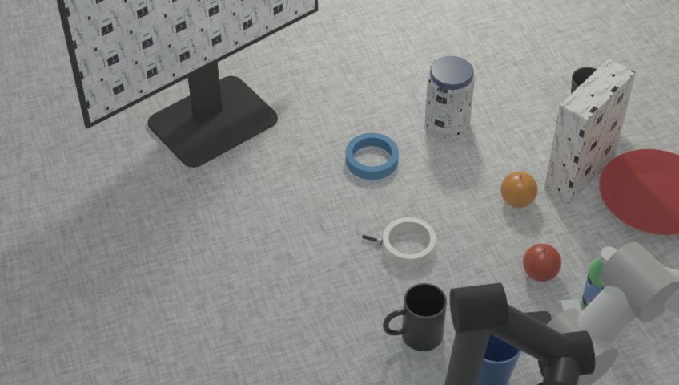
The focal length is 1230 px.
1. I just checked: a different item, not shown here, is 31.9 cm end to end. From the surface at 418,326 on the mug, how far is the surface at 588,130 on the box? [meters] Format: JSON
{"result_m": 0.47}
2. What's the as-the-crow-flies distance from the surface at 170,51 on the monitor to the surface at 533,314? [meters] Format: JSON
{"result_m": 0.8}
